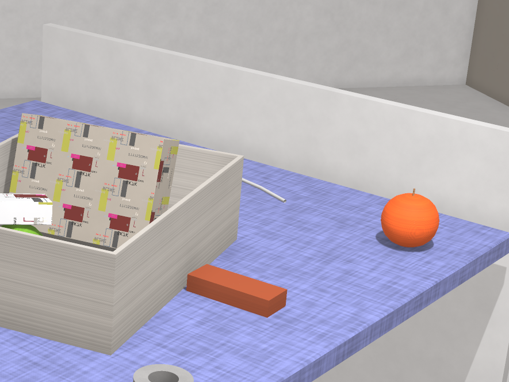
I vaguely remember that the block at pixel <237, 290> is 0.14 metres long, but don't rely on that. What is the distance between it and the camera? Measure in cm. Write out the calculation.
Real size ~ 12.4 cm
Edges: (188, 275), (285, 305)
Size in pixels = sqrt((285 - 188)**2 + (305 - 275)**2) = 102 px
Focal length ~ 1260 px
Distance from the camera = focal length * real size / size in pixels = 1260 * 12.4 / 102 = 153.2 cm
